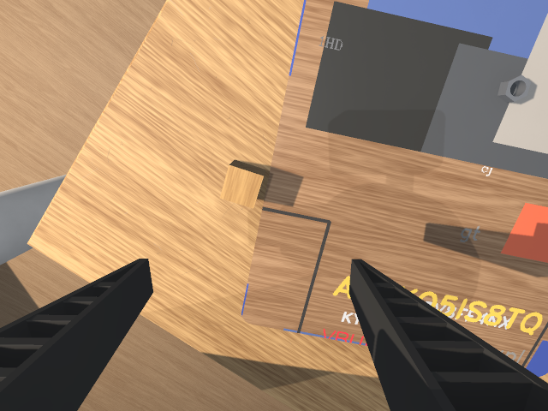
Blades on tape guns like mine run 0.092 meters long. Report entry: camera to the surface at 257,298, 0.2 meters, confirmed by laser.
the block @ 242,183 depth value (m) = 0.16
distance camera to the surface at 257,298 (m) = 0.2
